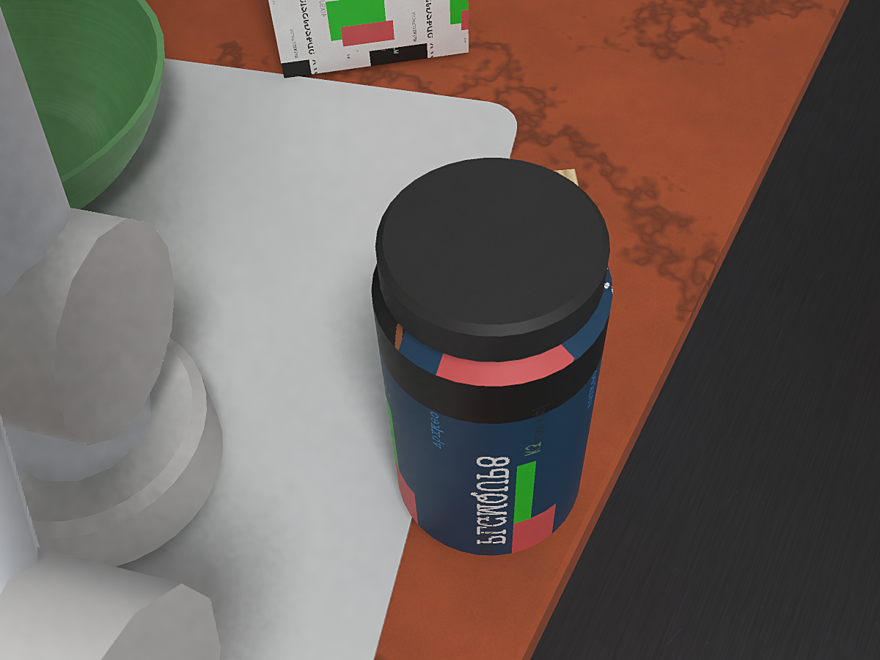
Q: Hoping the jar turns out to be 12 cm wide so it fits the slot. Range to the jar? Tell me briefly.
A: About 24.3 cm.
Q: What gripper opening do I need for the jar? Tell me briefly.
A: Something like 6 cm.
